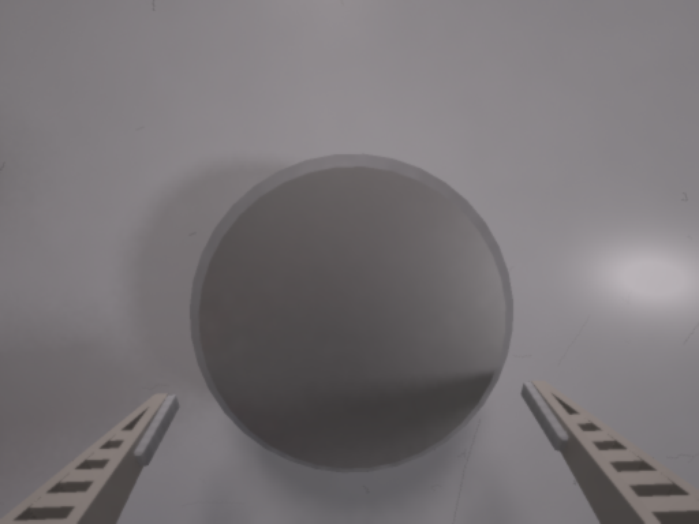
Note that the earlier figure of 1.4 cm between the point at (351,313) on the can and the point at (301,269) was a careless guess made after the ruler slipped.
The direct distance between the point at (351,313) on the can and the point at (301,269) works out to 1.7 cm.
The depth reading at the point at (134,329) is 11.9 cm.
